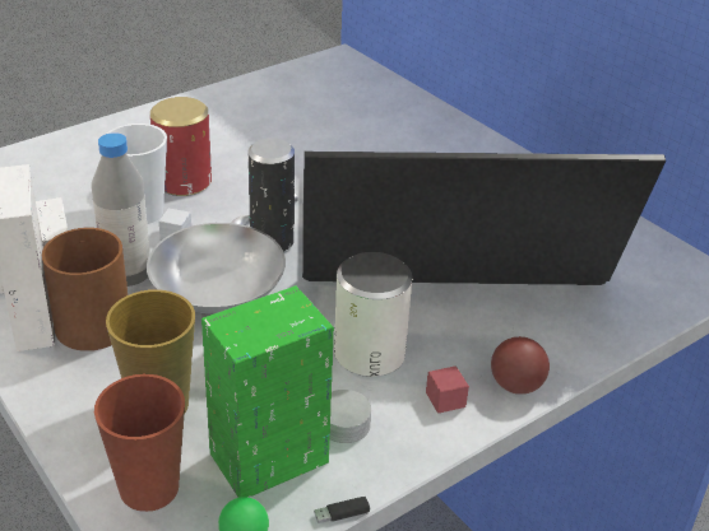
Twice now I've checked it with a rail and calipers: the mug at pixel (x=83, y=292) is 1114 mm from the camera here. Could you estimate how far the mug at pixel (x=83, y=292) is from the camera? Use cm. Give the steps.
Depth = 111.4 cm (given)
Answer: 111.4 cm
